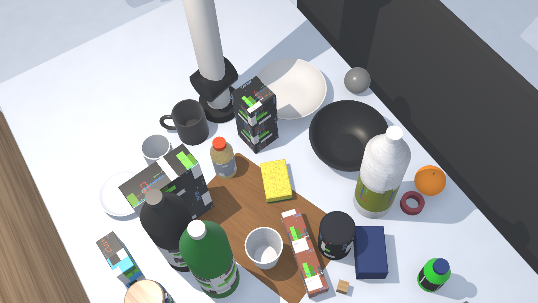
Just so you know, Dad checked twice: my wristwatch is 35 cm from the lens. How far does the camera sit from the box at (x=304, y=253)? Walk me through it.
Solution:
Real span ≈ 4.4 cm
Edges: (294, 256), (314, 249)
Span in pixels = √((314 - 294)² + (256 - 249)²) = 21 px
Focal length ≈ 530 px
Distance = focal length × real span / span in pixels = 530 × 4.4 / 21 = 111.0 cm
